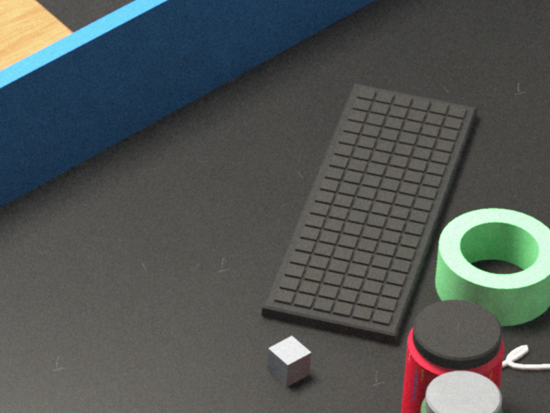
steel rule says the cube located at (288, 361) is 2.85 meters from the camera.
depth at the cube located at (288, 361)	2.85 meters
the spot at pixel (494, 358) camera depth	2.77 meters
